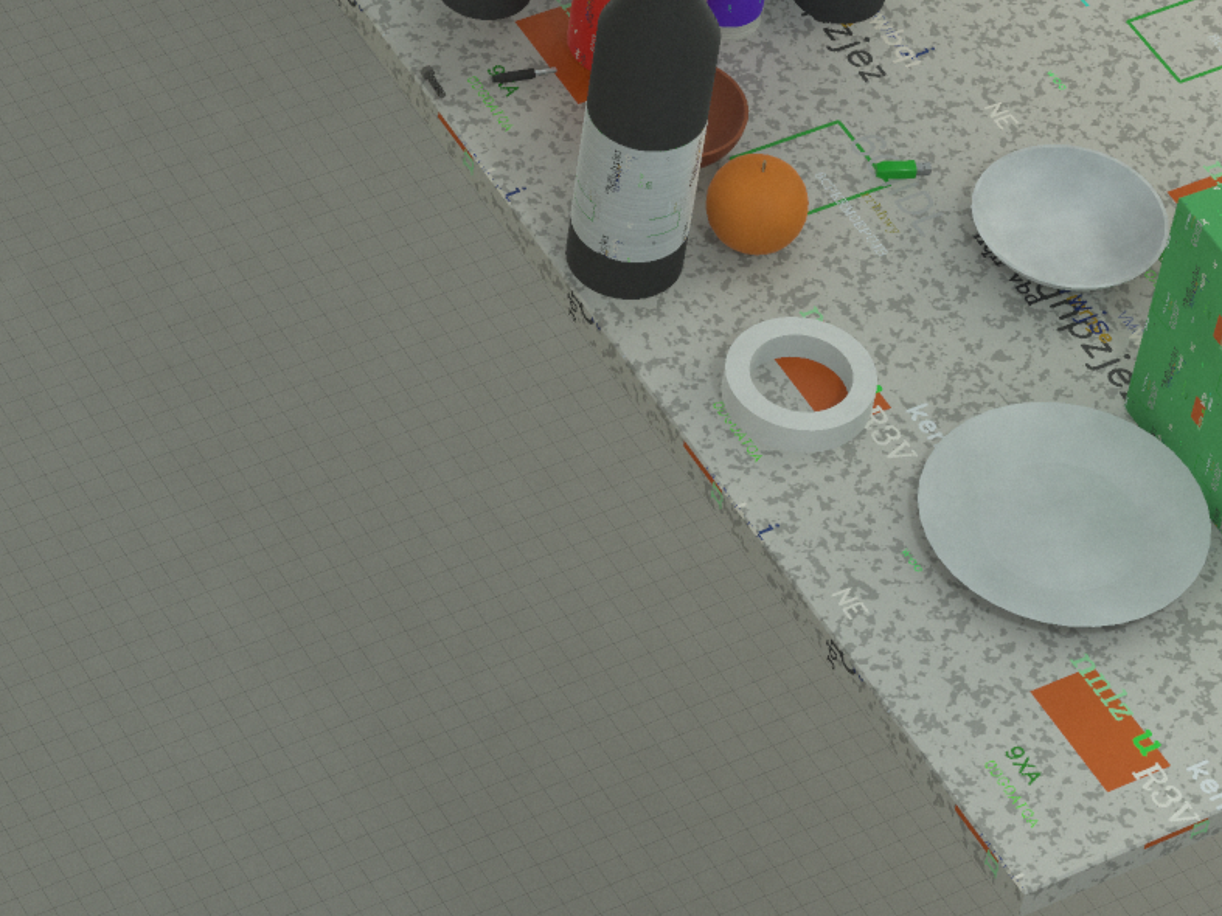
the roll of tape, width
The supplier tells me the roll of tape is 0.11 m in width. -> 0.11 m.
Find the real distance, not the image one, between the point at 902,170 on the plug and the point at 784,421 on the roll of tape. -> 0.29 m.
